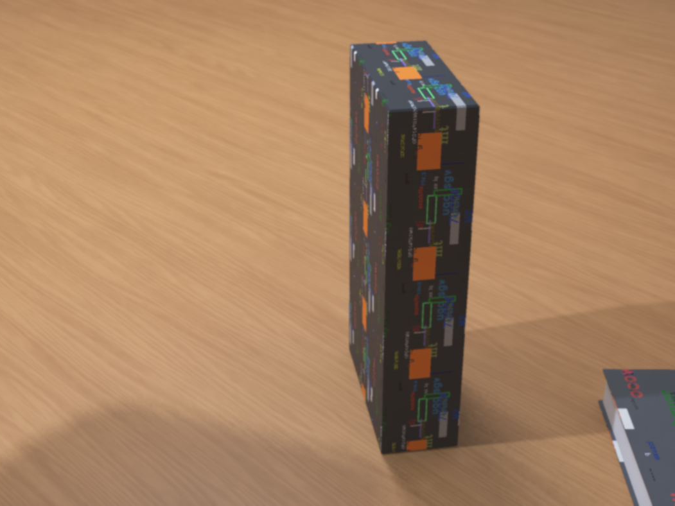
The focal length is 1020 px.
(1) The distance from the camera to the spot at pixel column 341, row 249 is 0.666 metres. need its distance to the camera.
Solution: 0.666 metres
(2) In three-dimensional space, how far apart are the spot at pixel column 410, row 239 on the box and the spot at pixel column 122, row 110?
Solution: 0.527 metres
